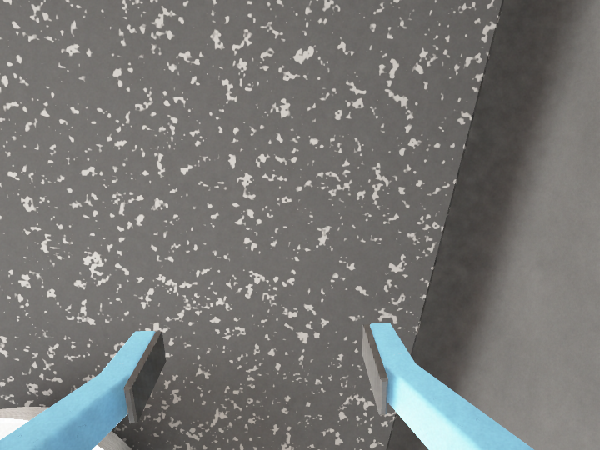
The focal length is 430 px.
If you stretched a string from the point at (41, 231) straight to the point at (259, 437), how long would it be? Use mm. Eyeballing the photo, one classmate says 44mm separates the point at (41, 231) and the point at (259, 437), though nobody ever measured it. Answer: 229mm
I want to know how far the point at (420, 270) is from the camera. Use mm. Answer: 314mm
